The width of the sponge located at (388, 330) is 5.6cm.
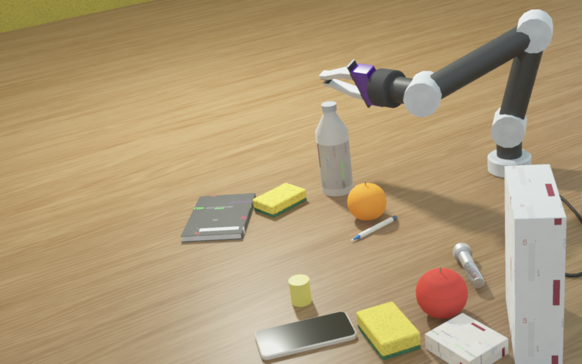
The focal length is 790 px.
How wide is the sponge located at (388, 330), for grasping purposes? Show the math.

Actual span = 5.6 cm (as stated)
So the width is 5.6 cm.
